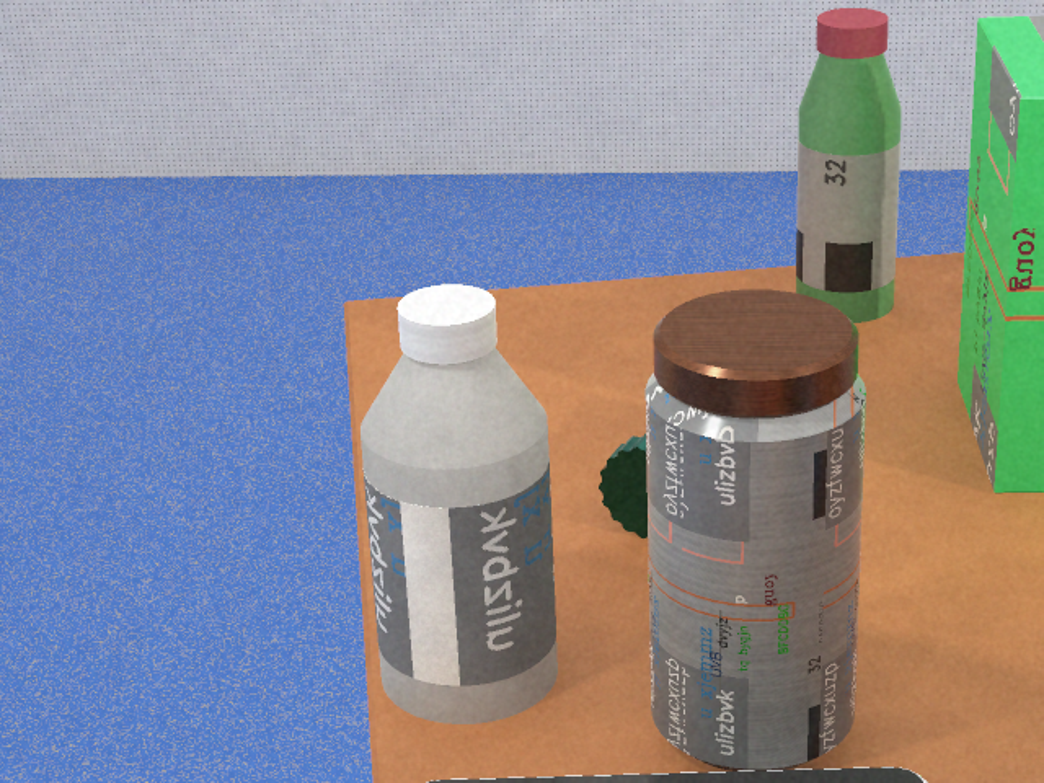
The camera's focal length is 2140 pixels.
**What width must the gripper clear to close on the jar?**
About 6.3 centimetres

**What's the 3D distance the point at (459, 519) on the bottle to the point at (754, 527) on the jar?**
About 9.5 centimetres

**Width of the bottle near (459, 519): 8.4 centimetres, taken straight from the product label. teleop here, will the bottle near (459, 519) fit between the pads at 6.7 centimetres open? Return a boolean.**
False

